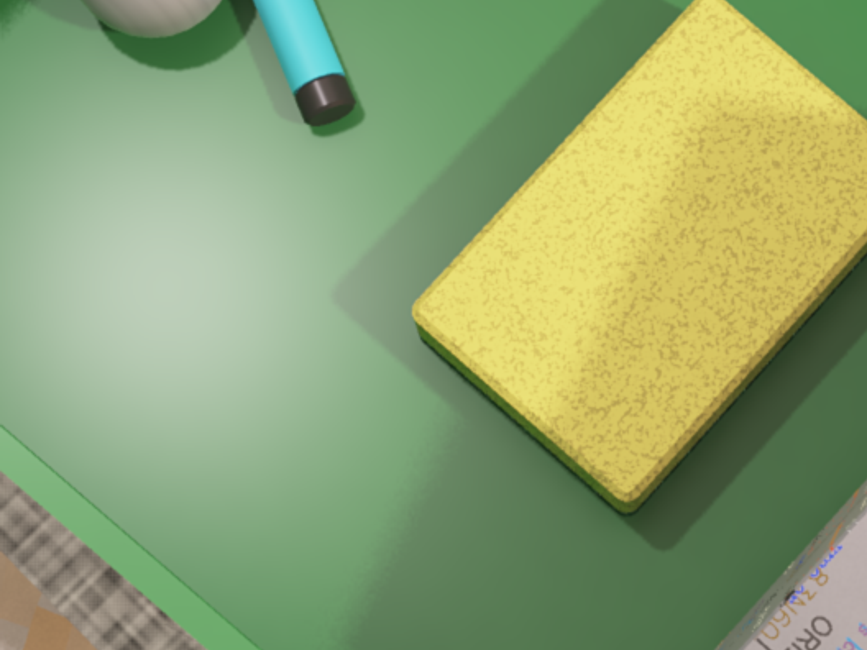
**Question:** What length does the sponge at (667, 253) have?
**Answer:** 116 mm.

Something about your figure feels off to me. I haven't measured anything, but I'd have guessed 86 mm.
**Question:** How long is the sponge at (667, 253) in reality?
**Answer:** 116 mm.

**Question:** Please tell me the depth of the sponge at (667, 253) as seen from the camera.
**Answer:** 730 mm.

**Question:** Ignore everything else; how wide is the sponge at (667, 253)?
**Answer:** 76 mm.

